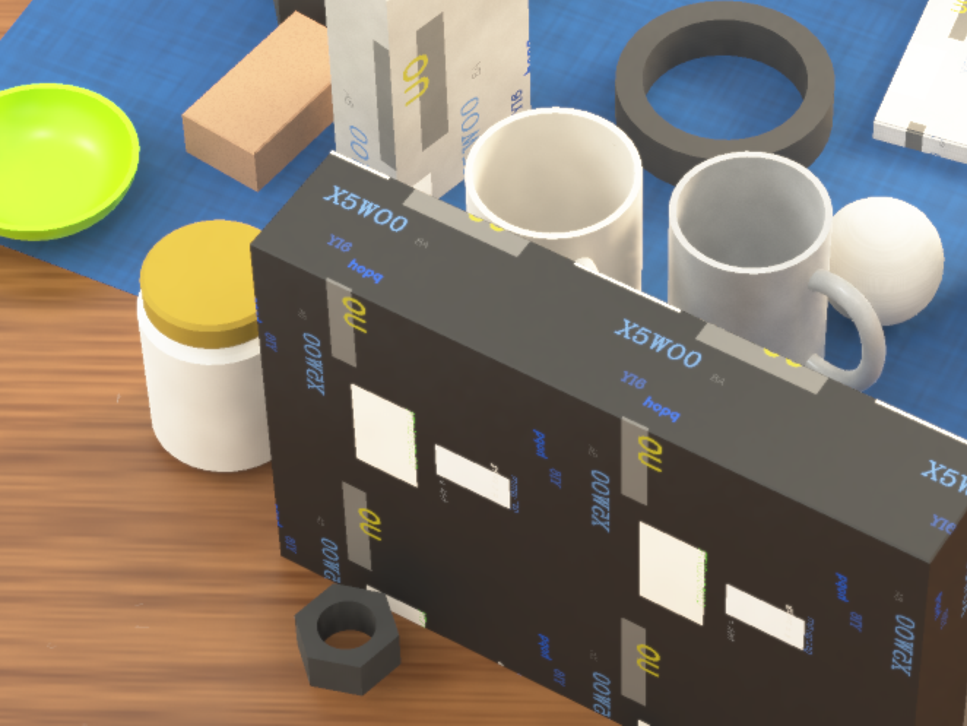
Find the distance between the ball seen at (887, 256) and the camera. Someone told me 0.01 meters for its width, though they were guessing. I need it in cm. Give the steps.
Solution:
Real size ≈ 5.5 cm
Edges: (843, 209), (931, 300)
Size in pixels = √((931 − 843)² + (300 − 209)²) = 127 px
Focal length ≈ 4160 px
Distance = focal length × real size / size in pixels = 4160 × 5.5 / 127 = 180.2 cm
